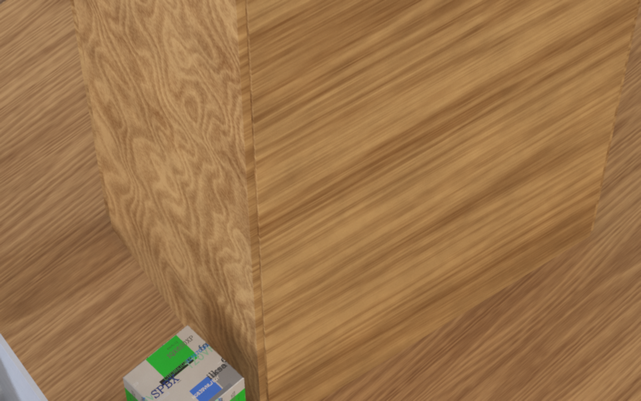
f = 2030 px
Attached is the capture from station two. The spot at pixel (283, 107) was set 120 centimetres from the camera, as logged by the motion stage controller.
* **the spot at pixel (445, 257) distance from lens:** 149 centimetres
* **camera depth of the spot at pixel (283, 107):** 120 centimetres
